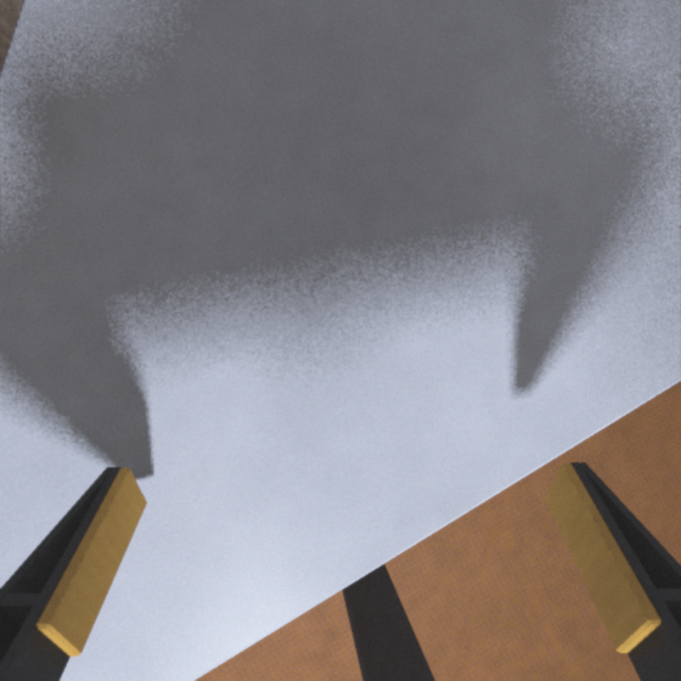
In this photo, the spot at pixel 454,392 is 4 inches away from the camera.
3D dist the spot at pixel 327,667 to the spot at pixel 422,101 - 37.5 inches
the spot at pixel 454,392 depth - 4 inches
